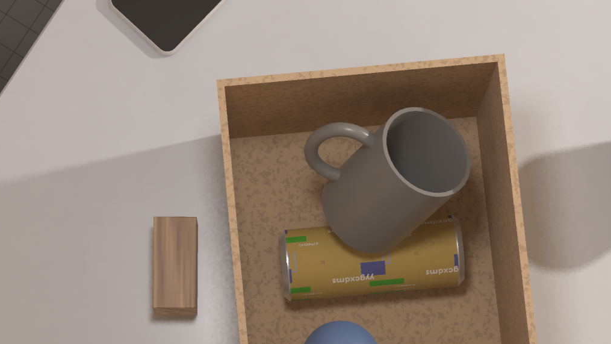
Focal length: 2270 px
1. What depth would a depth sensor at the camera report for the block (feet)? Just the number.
5.5
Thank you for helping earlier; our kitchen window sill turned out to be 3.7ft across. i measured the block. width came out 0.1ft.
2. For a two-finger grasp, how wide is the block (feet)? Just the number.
0.1
